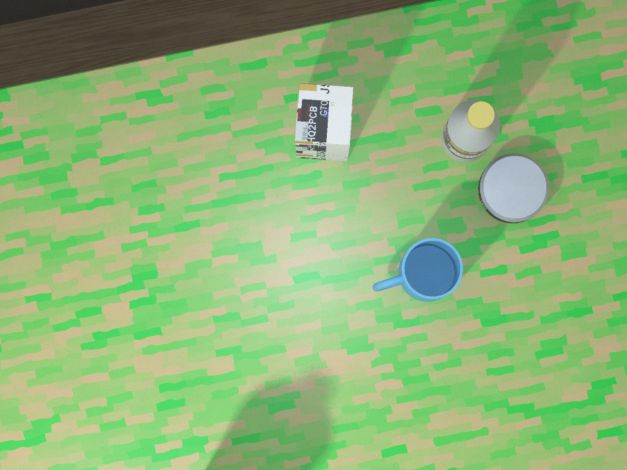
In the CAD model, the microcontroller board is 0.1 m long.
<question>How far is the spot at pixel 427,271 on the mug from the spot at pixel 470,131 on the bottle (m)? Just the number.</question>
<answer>0.24</answer>
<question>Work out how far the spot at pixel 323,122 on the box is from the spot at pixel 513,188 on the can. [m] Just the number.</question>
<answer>0.28</answer>
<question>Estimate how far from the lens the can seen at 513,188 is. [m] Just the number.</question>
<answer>2.39</answer>
